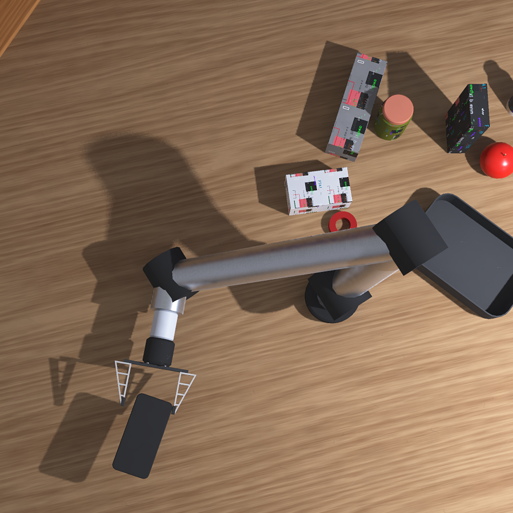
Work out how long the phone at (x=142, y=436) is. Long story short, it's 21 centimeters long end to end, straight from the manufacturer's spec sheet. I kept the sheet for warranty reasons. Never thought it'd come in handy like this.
21 centimeters.

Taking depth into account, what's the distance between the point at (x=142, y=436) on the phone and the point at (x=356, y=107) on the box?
Around 111 centimeters.

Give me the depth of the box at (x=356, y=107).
Around 230 centimeters.

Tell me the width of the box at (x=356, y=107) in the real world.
Around 9 centimeters.

